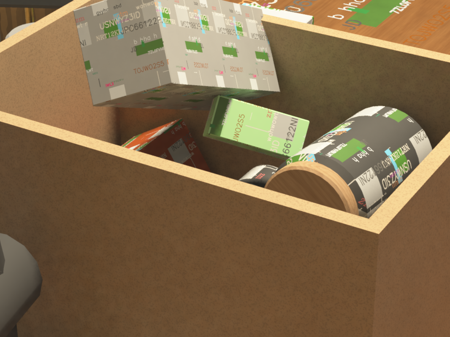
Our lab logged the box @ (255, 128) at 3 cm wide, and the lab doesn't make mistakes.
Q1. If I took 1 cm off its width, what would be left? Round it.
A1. That comes to 2 cm.

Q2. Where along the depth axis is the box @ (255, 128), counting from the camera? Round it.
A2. Depth: 88 cm.

